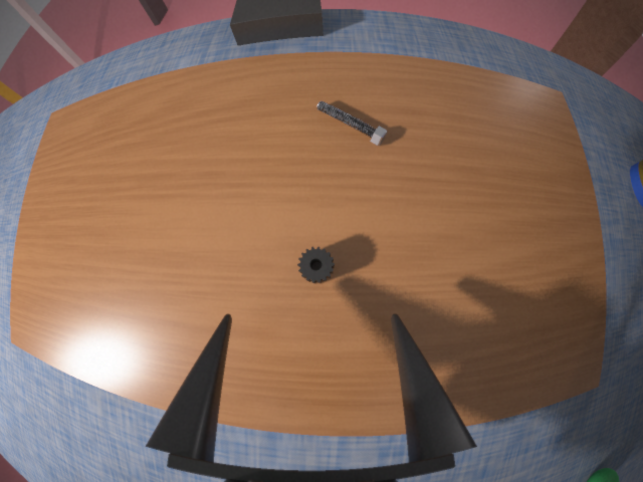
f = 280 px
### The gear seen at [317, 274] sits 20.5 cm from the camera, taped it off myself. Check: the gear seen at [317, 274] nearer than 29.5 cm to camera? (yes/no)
Yes.

